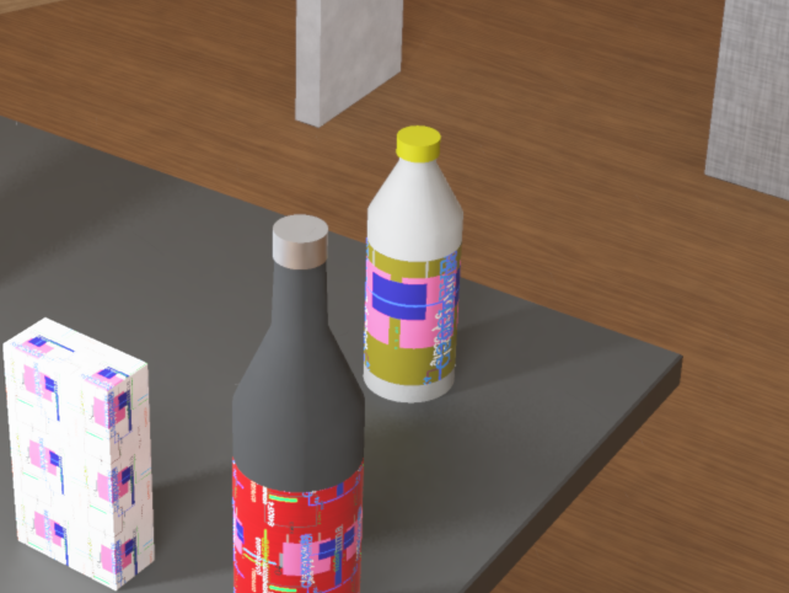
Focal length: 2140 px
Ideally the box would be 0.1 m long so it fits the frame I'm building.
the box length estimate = 0.16 m.
